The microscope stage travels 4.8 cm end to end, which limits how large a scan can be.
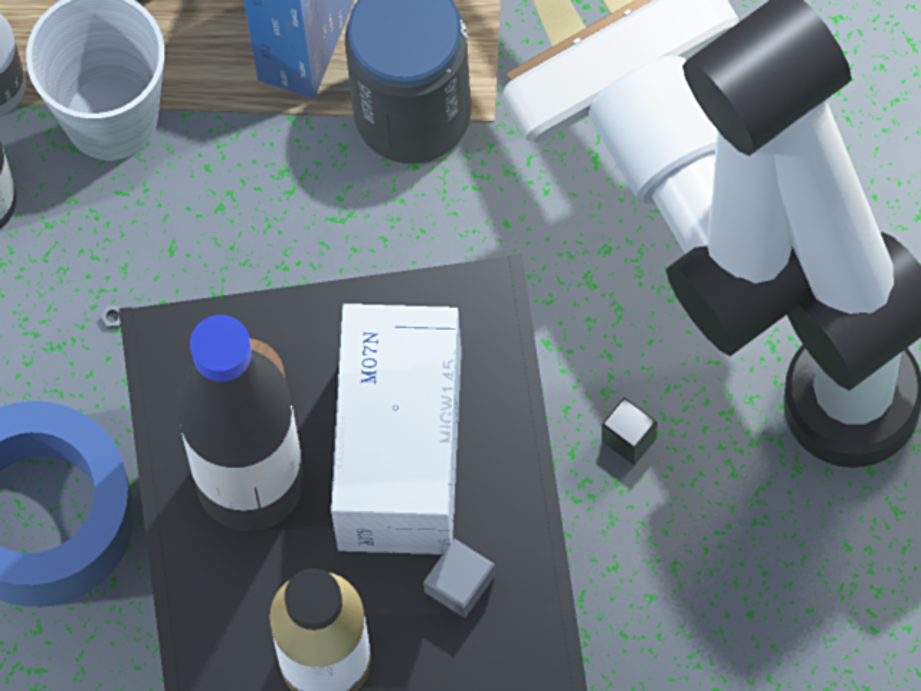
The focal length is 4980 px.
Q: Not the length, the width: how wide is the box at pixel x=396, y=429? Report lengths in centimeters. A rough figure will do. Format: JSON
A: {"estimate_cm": 6}
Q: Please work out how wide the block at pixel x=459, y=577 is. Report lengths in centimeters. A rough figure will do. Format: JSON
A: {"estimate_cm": 3}
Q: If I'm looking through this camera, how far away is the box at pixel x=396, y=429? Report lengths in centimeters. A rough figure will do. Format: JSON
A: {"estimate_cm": 269}
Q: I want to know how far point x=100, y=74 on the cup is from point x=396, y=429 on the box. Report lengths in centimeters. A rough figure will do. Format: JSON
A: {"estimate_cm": 52}
